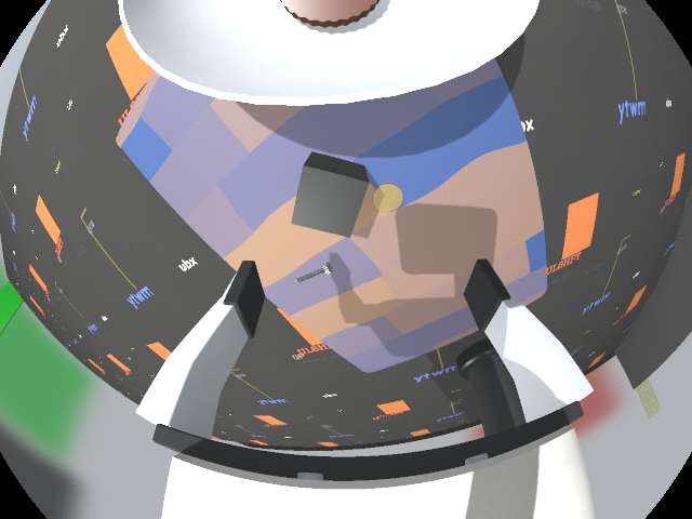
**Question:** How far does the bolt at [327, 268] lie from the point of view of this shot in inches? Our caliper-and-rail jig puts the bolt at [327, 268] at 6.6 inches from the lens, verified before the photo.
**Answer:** 6.6 inches

